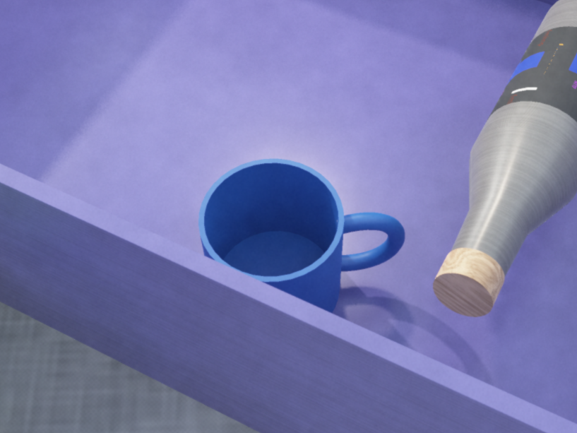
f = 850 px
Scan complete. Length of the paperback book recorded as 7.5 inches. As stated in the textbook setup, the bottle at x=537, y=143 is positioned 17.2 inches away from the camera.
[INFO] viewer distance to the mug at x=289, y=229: 21.2 inches
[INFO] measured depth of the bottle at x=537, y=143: 17.2 inches
